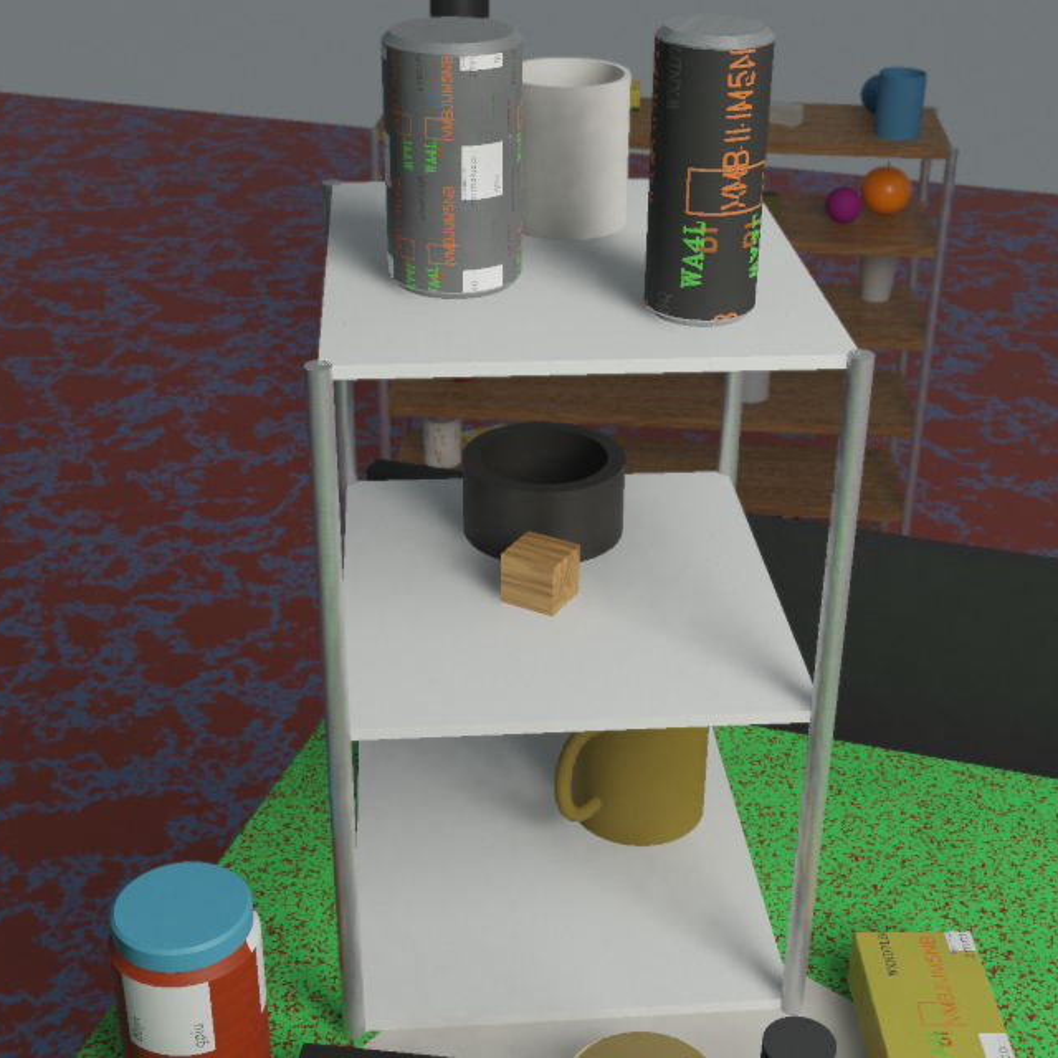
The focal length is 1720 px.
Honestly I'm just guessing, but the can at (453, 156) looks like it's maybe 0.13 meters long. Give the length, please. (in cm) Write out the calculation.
Depth ≈ 81.4 cm
Endpoints: (451, 17), (451, 298)
Apparent size = 298 - 17 = 281 px
True size = depth * apparent size / focal length = 81.4 * 281 / 1720 = 13.3 cm
